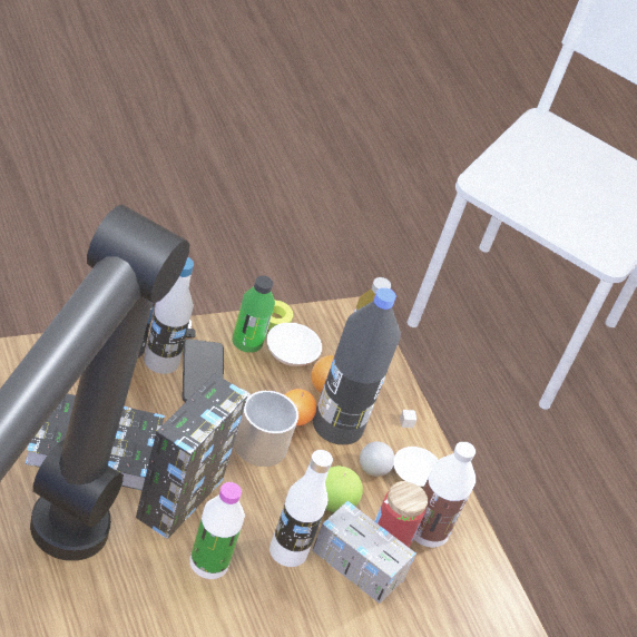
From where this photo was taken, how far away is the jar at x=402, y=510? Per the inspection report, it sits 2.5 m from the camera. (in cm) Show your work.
Depth ≈ 250.0 cm (your figure)
So the depth is 250.0 cm.
